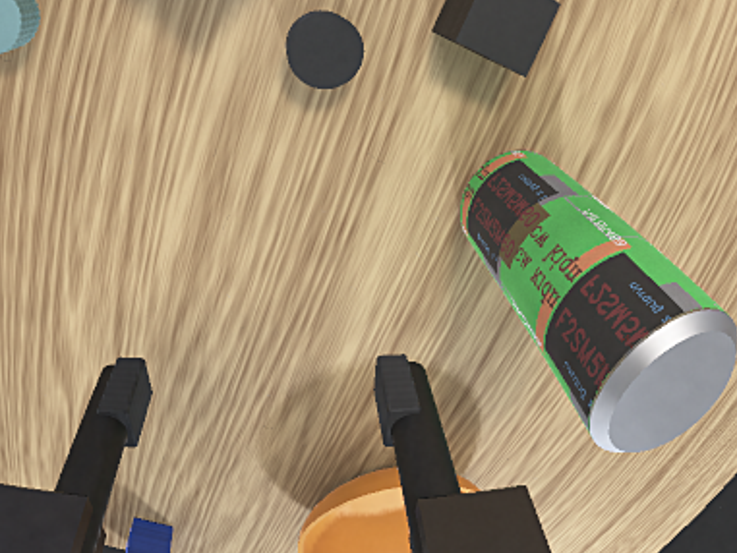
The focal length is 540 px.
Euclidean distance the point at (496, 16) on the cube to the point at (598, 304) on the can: 0.1m
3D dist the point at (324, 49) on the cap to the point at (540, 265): 0.11m
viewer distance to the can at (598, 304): 0.14m
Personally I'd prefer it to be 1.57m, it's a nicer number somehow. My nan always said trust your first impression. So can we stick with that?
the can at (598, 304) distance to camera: 0.14m
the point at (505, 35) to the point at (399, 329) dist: 0.15m
